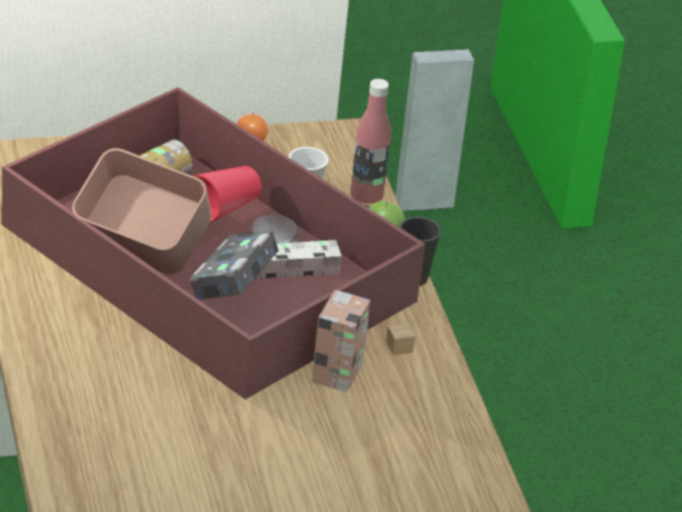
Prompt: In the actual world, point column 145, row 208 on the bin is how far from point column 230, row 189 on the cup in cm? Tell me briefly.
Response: ~15 cm

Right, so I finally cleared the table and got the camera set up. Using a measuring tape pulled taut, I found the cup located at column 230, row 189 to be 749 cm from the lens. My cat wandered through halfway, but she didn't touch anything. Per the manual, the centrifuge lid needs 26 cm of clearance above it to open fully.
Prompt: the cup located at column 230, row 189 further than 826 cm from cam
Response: No.

